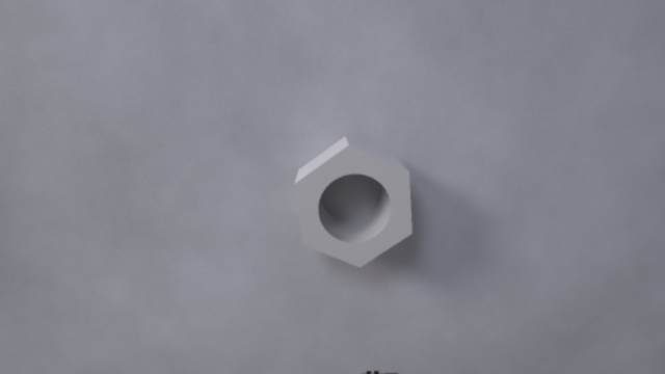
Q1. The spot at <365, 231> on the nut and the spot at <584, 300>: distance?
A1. 10.6 cm

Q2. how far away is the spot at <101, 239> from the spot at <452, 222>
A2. 14.2 cm

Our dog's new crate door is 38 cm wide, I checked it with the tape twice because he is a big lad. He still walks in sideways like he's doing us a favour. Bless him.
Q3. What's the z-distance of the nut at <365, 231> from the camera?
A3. 13.9 cm

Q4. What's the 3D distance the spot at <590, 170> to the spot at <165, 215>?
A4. 16.8 cm

